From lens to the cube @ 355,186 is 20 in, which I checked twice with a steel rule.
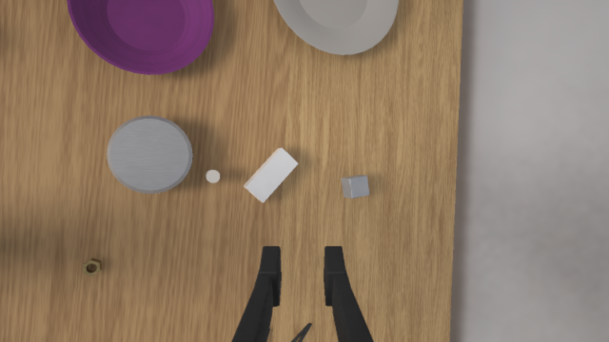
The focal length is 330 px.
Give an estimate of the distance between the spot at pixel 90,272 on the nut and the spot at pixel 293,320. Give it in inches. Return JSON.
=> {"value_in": 11.3}
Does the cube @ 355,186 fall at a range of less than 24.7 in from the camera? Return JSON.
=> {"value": true}
